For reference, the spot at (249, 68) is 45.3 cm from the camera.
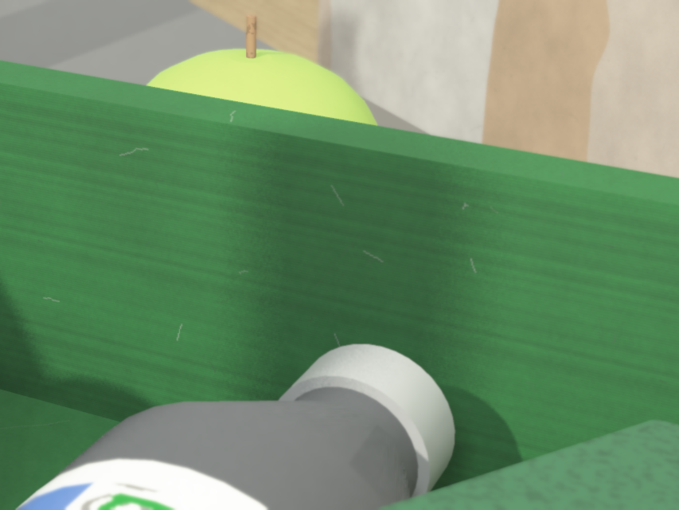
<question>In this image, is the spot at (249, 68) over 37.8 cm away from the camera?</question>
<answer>yes</answer>
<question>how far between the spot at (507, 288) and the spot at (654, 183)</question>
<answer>4.4 cm</answer>
